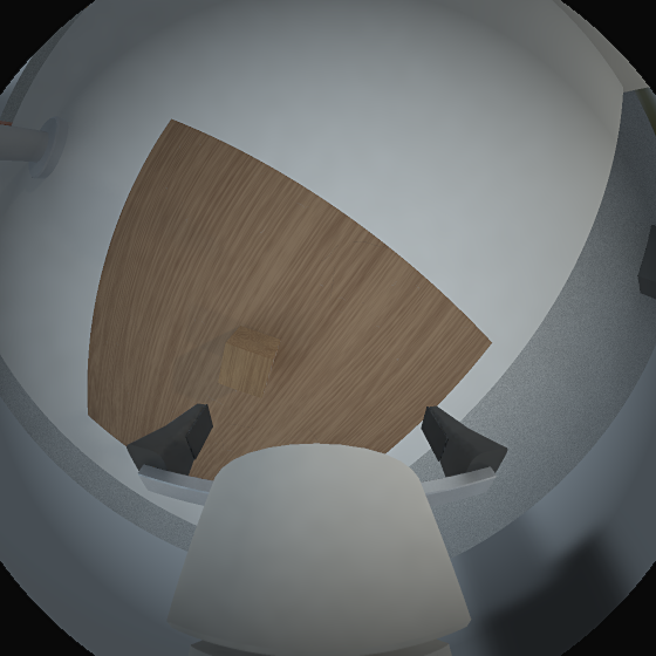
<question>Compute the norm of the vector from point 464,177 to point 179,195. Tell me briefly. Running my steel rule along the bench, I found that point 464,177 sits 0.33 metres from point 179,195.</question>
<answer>The straight-line distance between point 464,177 and point 179,195 is 0.33 metres.</answer>
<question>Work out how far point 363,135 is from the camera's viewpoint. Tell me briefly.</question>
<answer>Point 363,135 has a depth from the camera of 0.21 metres.</answer>
